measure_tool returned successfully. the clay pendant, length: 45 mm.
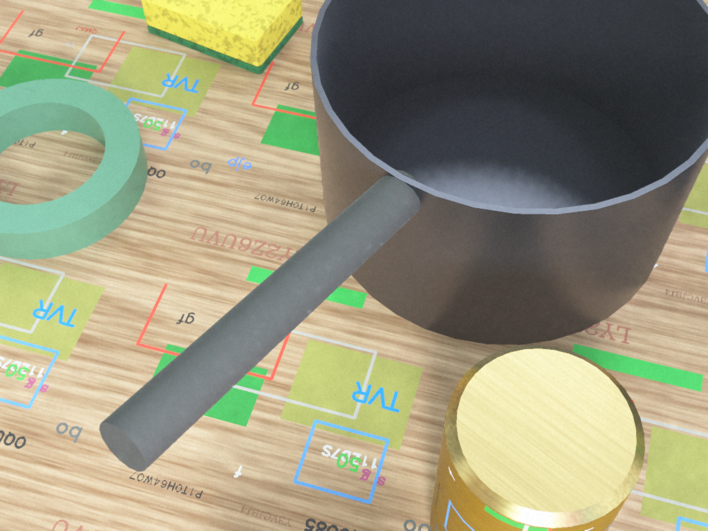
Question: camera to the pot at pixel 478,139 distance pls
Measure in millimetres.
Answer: 584 mm

